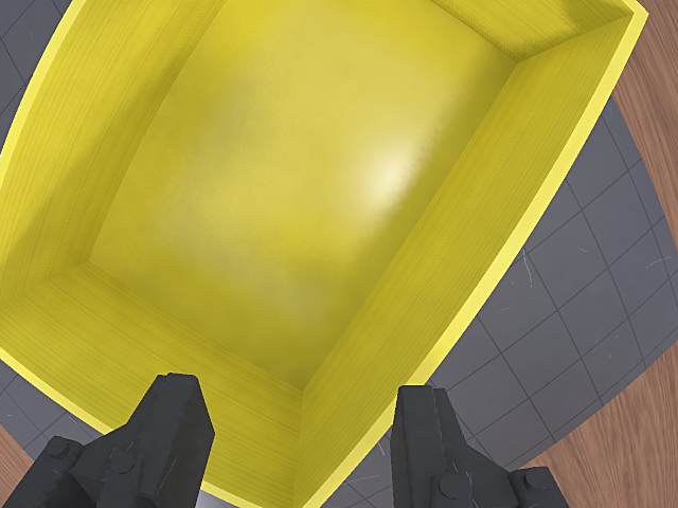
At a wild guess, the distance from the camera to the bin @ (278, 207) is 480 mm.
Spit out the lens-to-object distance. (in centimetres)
About 18.3 centimetres.

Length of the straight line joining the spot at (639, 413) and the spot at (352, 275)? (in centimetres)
Somewhere around 22.7 centimetres.

